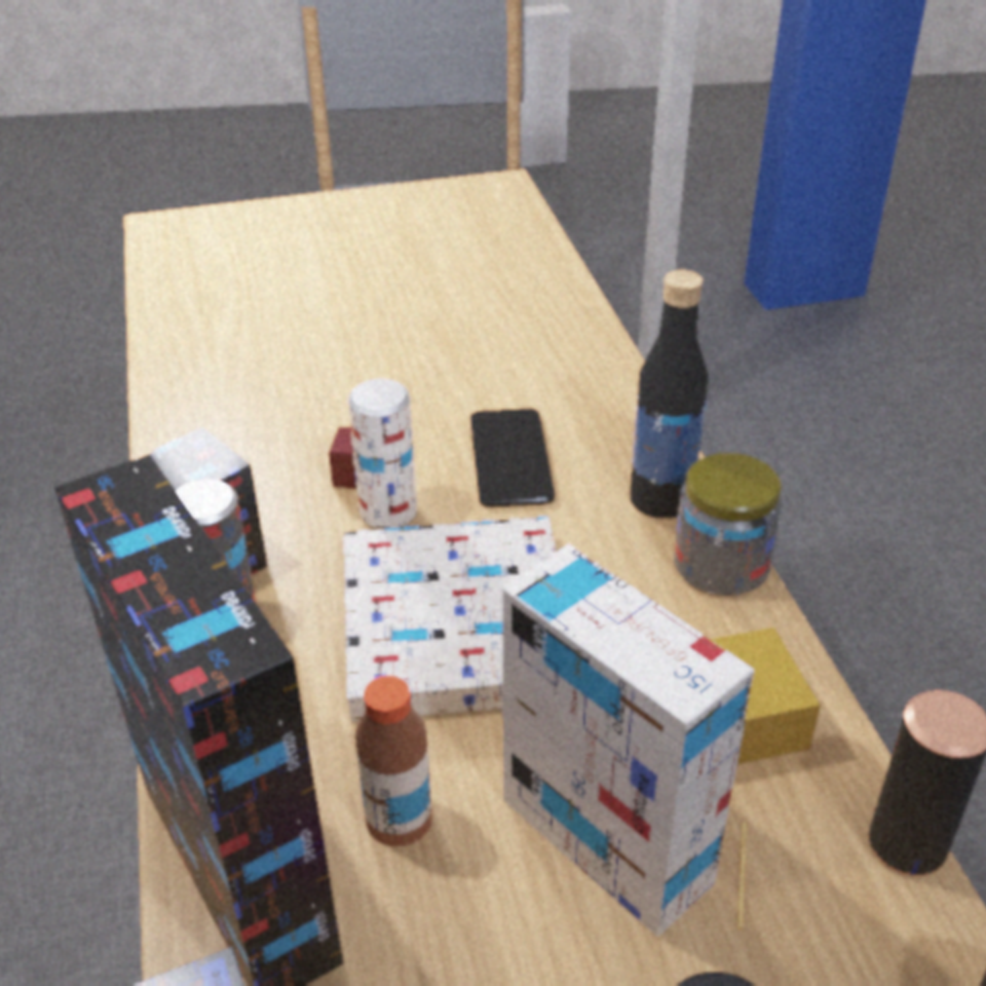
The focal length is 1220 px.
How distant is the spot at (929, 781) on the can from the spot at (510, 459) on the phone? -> Approx. 53 centimeters
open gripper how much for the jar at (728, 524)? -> Approx. 8 centimeters
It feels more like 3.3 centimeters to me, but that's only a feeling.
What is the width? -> Approx. 8 centimeters
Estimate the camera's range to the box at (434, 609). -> Approx. 99.4 centimeters
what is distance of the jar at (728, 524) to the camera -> Approx. 99 centimeters
